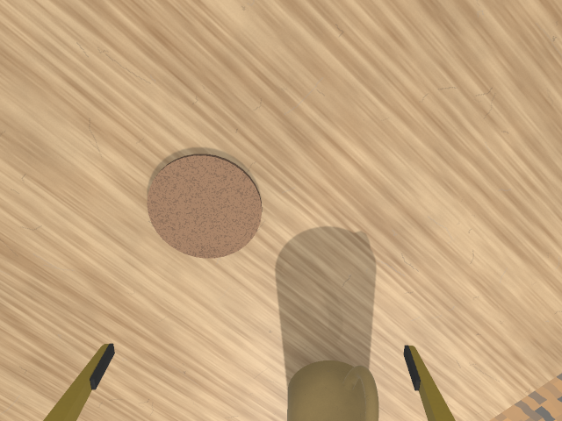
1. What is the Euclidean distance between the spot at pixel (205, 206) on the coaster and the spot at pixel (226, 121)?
67 mm
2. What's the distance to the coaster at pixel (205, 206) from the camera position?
371 mm
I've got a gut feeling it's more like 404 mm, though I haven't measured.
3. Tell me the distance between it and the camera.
371 mm
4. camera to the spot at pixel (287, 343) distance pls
431 mm
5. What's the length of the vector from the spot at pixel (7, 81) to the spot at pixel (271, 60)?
179 mm
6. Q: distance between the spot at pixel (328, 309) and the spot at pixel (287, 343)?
51 mm
